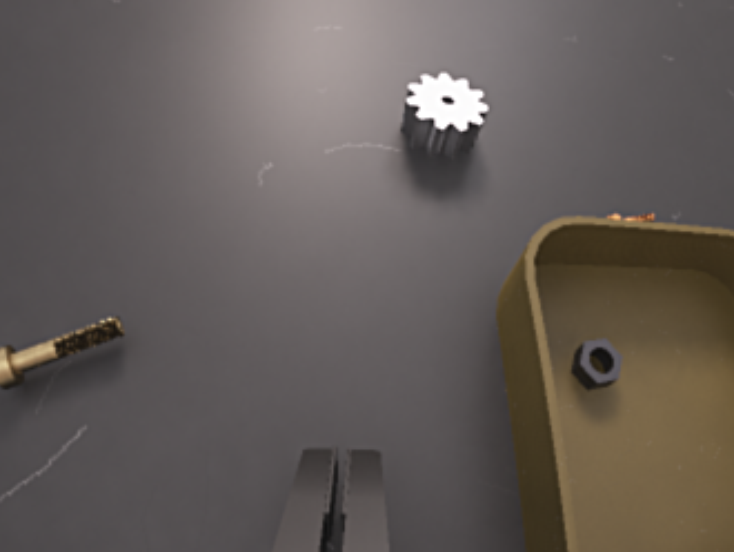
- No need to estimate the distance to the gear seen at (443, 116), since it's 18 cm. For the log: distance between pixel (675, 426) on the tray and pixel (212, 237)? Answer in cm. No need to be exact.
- 15 cm
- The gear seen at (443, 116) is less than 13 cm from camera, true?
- no
